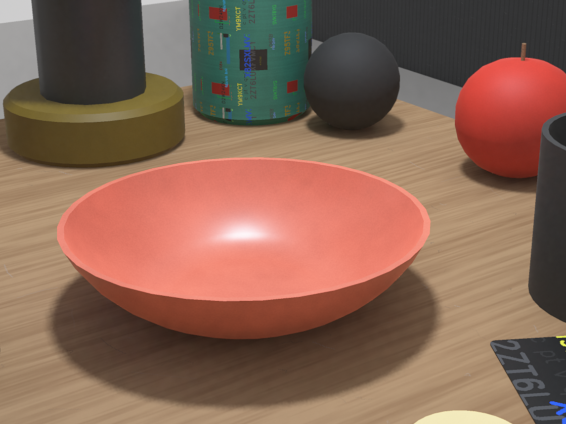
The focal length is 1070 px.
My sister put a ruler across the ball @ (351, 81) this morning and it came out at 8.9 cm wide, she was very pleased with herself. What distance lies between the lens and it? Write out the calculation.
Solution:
True size = 8.9 cm, as given
Endpoints: (303, 81), (399, 81)
Apparent size = 399 - 303 = 96 px
Distance from the camera = focal length * true size / apparent size = 1070 * 8.9 / 96 = 99.2 cm
